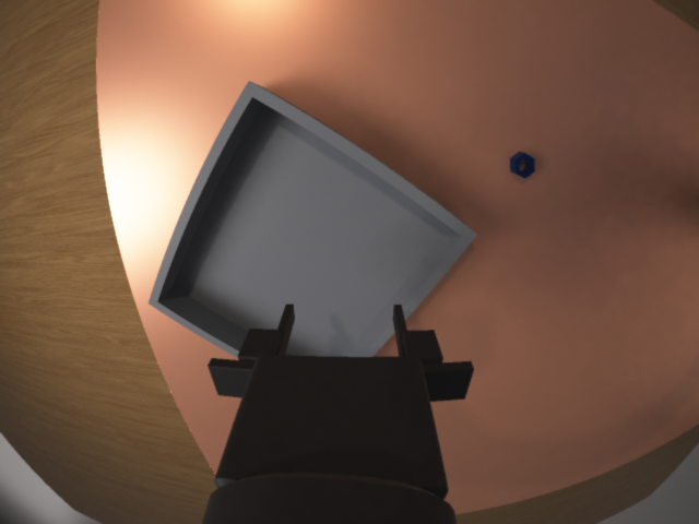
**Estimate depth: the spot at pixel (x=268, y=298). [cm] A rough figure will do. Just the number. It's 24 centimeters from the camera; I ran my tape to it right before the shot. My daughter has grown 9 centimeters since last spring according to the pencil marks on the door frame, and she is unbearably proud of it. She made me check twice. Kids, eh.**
24

